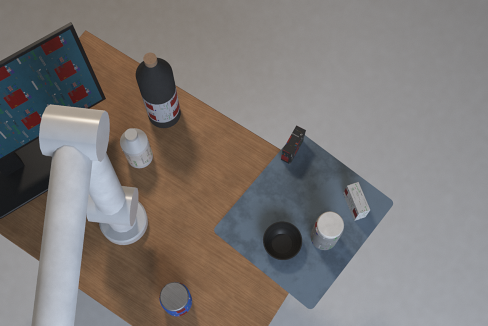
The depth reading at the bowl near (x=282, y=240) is 169 centimetres.
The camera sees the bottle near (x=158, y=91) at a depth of 158 centimetres.
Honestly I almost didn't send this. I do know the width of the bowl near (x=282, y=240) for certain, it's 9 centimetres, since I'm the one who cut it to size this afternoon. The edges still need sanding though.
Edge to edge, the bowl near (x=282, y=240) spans 9 centimetres.
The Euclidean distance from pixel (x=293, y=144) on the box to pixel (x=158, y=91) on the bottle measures 34 centimetres.
